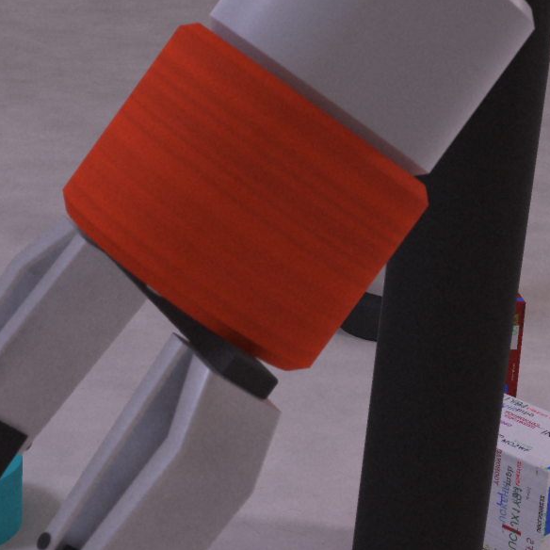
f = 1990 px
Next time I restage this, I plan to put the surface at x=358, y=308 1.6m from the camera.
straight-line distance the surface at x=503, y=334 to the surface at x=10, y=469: 0.565m.
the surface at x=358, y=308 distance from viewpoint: 1.649m.
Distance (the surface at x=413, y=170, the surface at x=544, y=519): 0.645m.
